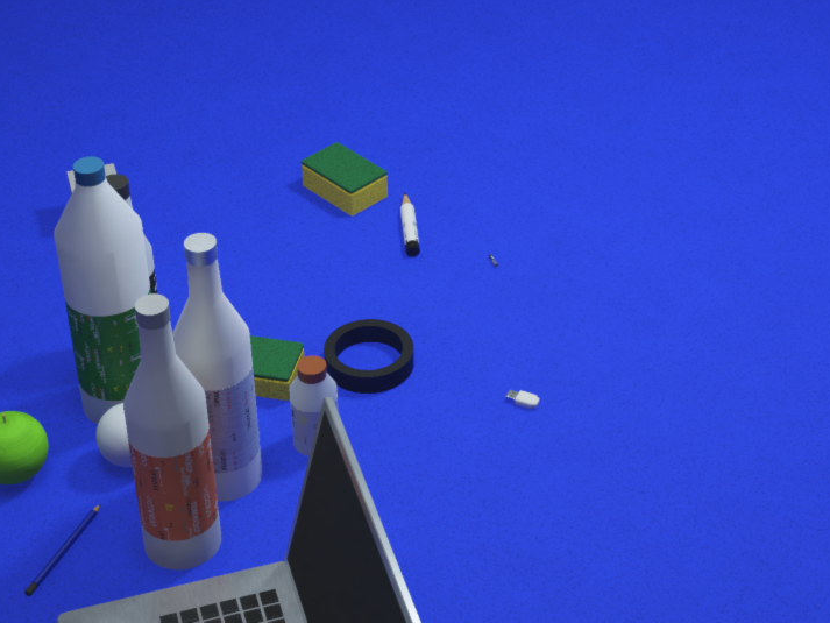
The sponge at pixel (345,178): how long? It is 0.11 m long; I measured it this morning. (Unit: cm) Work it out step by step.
True size ~ 11.0 cm (as stated)
So the length is 11.0 cm.
